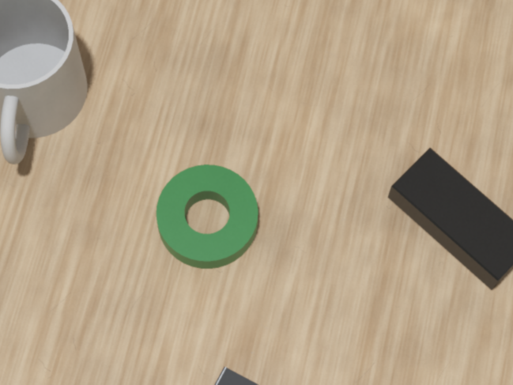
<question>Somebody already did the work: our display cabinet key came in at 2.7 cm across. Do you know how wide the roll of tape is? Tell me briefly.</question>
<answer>Width-wise, the roll of tape comes in at 7.1 cm.</answer>
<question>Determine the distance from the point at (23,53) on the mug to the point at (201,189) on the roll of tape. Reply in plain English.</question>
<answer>Straight-line distance, the point at (23,53) on the mug to the point at (201,189) on the roll of tape: 17.8 cm.</answer>
